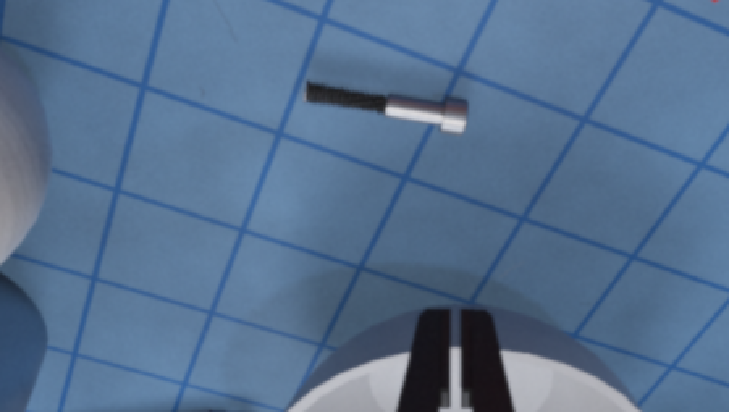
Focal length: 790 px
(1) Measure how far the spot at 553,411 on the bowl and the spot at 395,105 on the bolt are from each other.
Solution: About 12.2 cm
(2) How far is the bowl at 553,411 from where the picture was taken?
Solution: About 25.5 cm
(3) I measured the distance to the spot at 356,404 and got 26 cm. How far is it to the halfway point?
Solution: 13 cm
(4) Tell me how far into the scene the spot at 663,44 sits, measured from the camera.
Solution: About 18.3 cm
